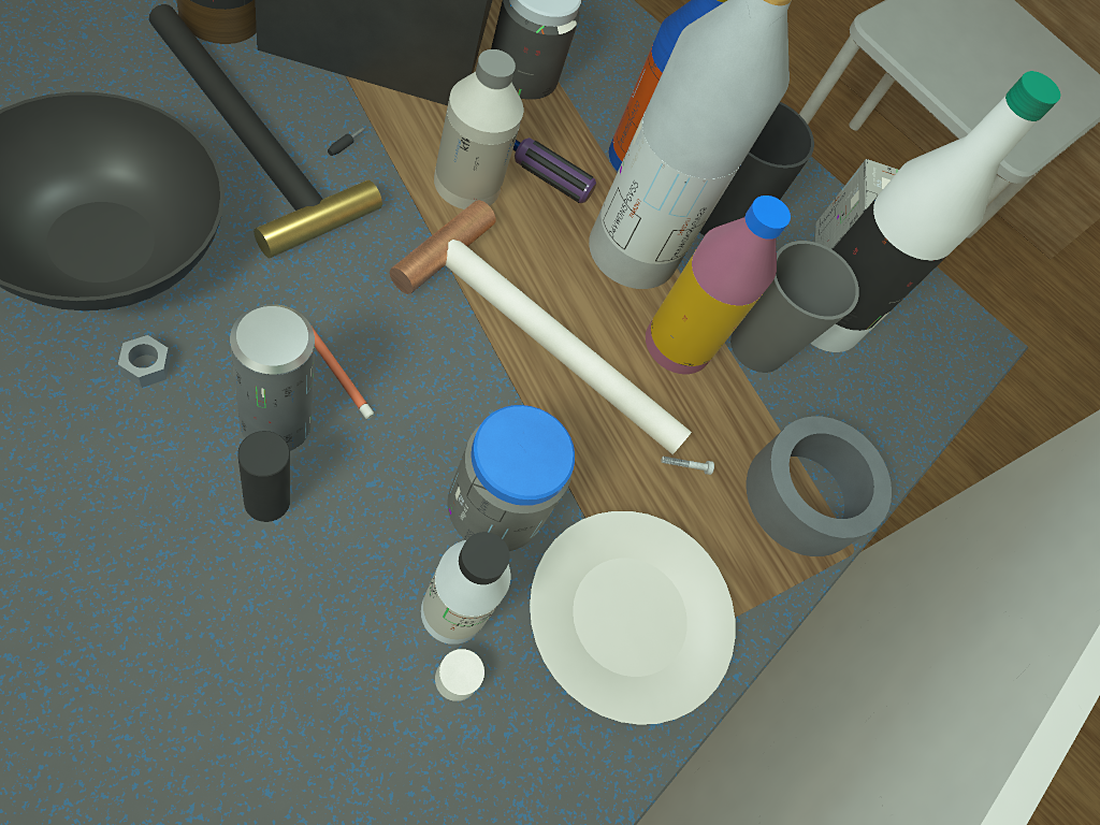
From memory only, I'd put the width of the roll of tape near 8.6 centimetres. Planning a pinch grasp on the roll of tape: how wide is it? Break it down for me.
Depth ≈ 77.7 cm
Endpoints: (769, 535), (868, 441)
Apparent span = √((868 − 769)² + (535 − 441)²) = 137 px
Focal length ≈ 930 px
Physical span = depth × apparent span / focal length = 77.7 × 137 / 930 = 11.4 cm
